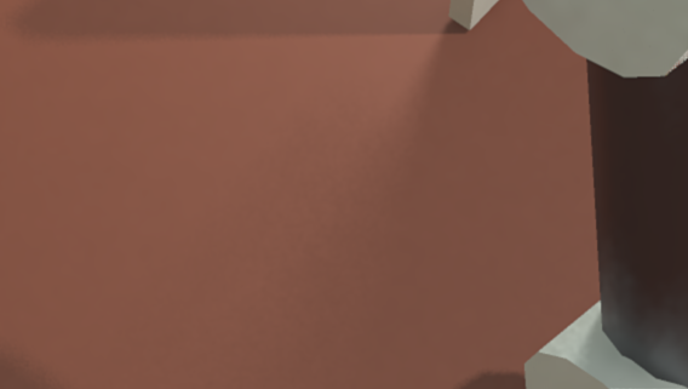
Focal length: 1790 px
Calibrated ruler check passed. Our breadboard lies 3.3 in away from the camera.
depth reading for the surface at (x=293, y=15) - 37.3 in
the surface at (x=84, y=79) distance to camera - 36.5 in
